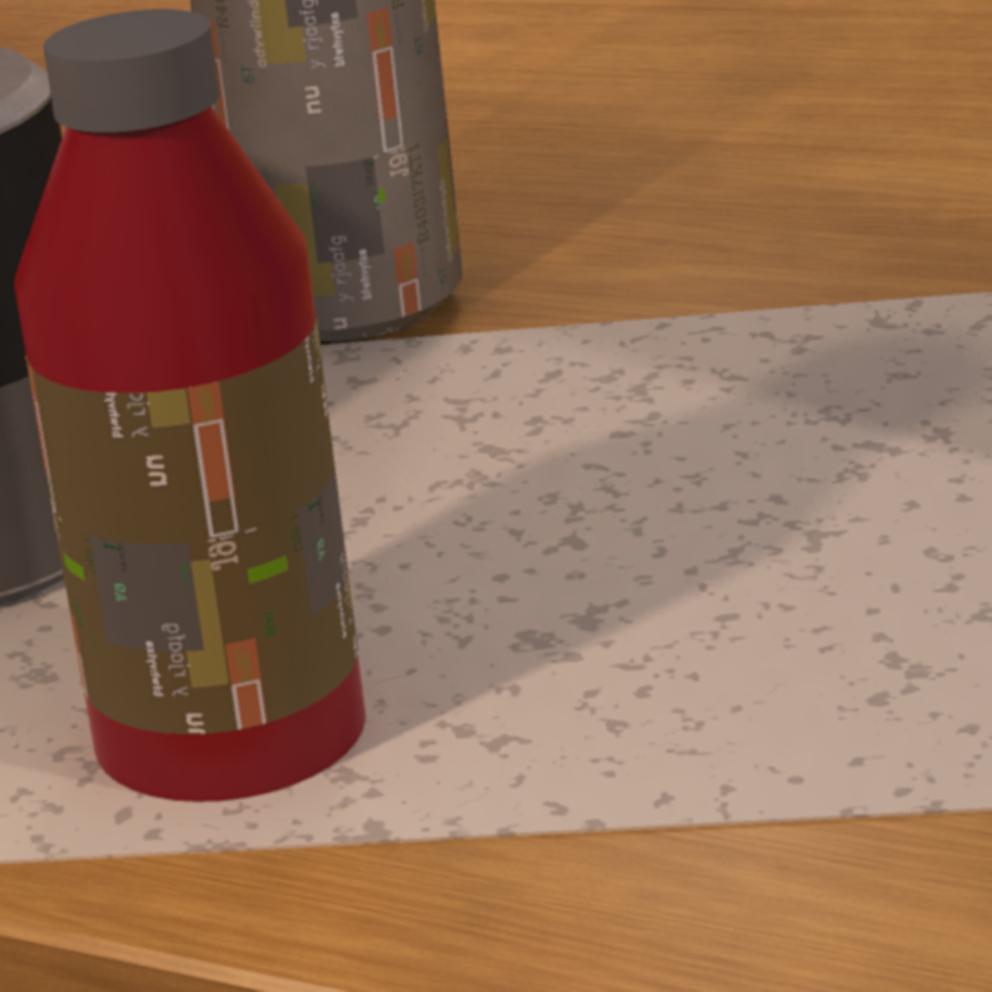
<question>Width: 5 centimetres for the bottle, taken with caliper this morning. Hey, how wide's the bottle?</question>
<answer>5 centimetres</answer>
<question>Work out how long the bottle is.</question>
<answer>~13.9 centimetres</answer>
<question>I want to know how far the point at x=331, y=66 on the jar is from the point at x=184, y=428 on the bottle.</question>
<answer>~20.3 centimetres</answer>
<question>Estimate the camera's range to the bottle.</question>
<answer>~47.8 centimetres</answer>
